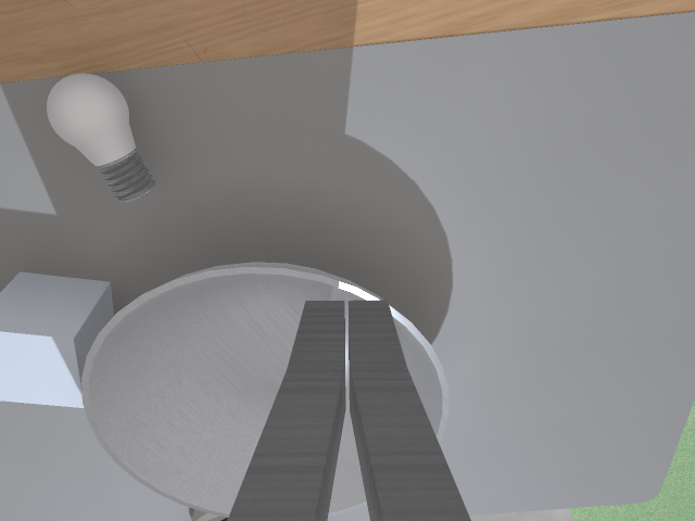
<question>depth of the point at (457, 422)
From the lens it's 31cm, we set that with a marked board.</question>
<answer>31cm</answer>
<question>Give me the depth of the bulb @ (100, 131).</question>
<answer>around 18.7cm</answer>
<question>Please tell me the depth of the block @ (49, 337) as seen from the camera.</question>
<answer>around 21.5cm</answer>
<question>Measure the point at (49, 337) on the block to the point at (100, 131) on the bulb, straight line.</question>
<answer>around 9cm</answer>
